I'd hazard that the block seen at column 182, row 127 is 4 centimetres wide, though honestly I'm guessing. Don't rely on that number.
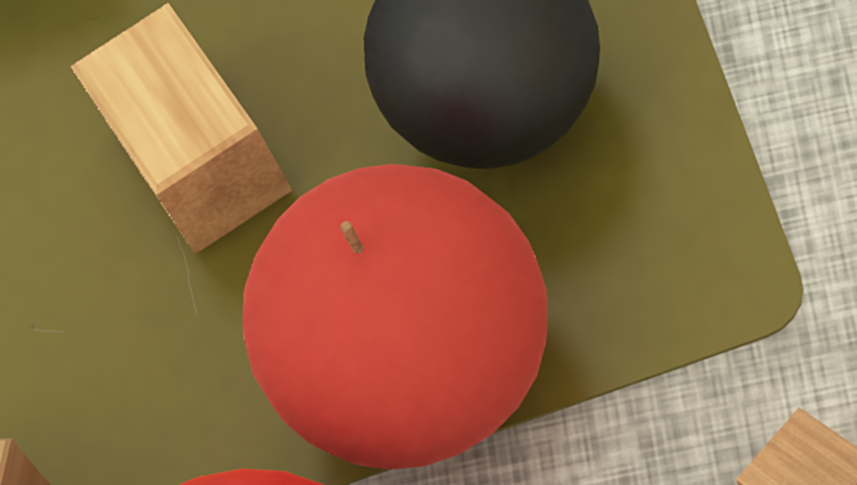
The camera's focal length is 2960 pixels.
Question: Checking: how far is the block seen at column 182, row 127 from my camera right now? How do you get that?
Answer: Physical span ≈ 2.9 cm
Edges: (132, 160), (232, 94)
Span in pixels = √((232 − 132)² + (160 − 94)²) = 120 px
Depth = focal length × physical span / span in pixels = 2960 × 2.9 / 120 = 71.5 cm
